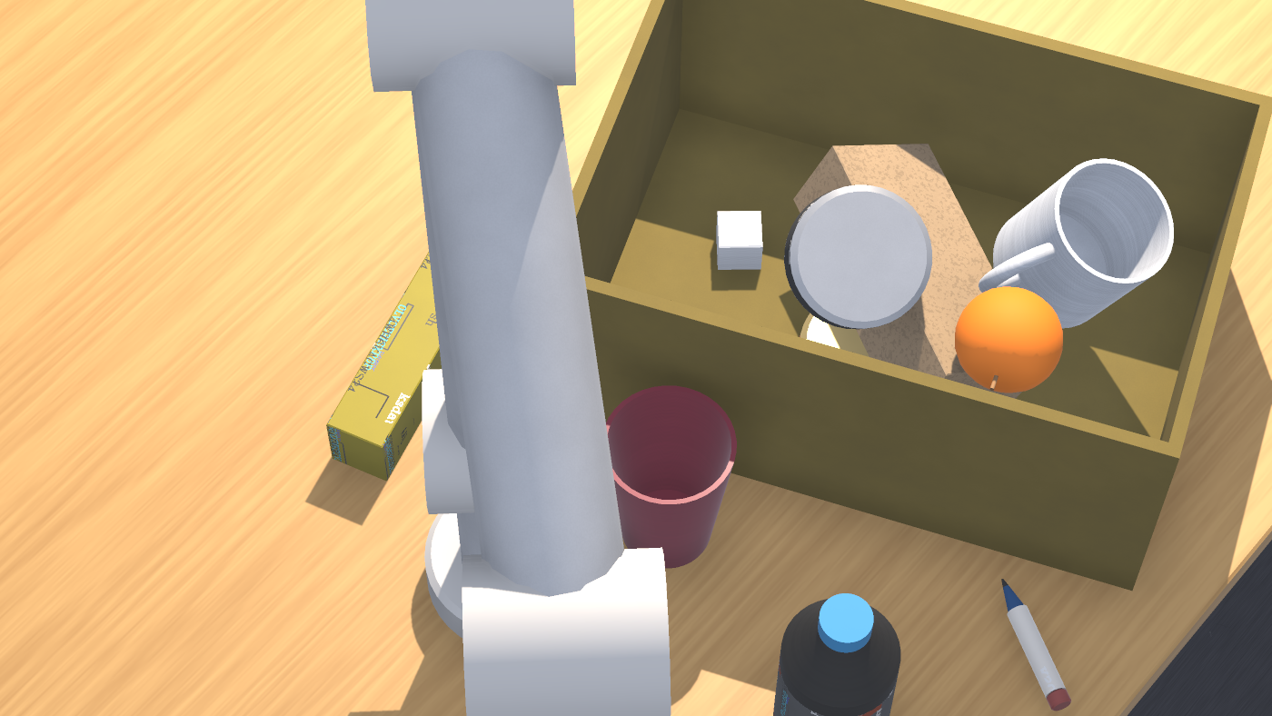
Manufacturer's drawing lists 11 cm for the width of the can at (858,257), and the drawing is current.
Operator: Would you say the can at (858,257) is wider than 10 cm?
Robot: Yes
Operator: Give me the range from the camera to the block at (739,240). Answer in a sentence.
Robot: The depth of the block at (739,240) is 232 cm.
